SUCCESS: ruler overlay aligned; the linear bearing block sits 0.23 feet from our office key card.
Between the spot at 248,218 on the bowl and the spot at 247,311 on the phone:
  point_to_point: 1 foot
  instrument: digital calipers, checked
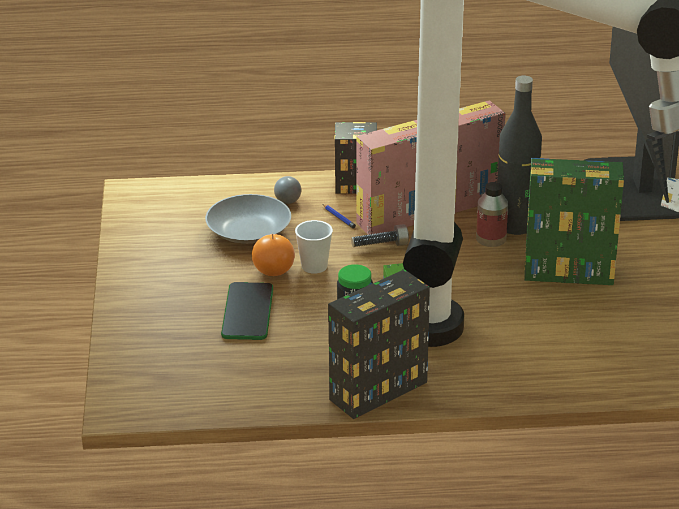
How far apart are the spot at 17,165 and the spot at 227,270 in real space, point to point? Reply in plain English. Between the spot at 17,165 and the spot at 227,270, the distance is 5.6 feet.
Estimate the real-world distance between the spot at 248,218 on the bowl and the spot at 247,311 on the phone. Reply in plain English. The vector from the spot at 248,218 on the bowl to the spot at 247,311 on the phone has a length of 1 foot.
